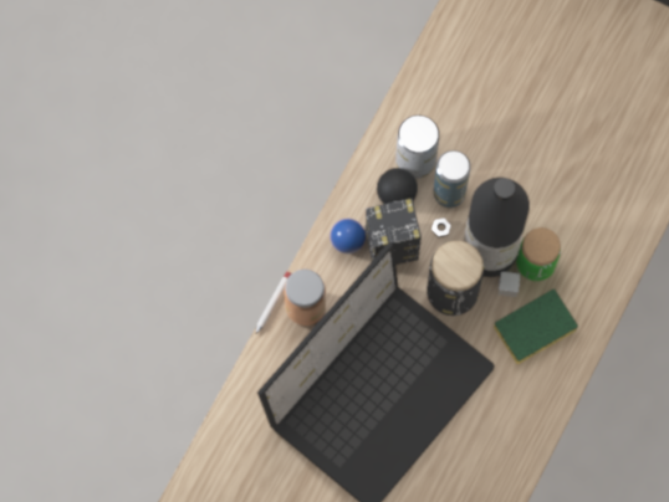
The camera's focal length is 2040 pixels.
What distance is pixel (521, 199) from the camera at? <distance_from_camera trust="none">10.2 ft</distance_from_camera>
Around 9.9 ft.

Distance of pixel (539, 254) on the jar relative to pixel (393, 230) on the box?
Around 0.8 ft.

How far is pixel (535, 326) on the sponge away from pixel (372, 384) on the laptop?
Around 0.9 ft.

